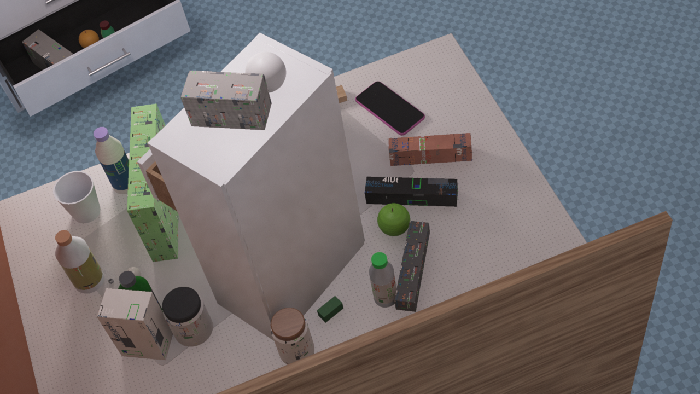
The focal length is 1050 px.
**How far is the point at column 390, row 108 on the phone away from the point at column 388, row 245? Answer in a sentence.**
From the point at column 390, row 108 on the phone to the point at column 388, row 245 it is 0.36 metres.

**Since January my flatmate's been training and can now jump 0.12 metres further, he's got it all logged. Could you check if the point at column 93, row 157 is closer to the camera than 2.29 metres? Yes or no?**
No

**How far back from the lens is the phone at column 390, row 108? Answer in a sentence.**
Relative to the camera, the phone at column 390, row 108 sits at a depth of 2.35 metres.

